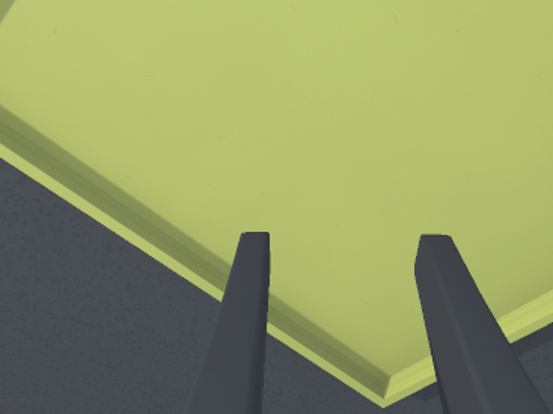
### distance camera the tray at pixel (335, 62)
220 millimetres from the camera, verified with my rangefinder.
The camera is separated from the tray at pixel (335, 62) by 220 millimetres.

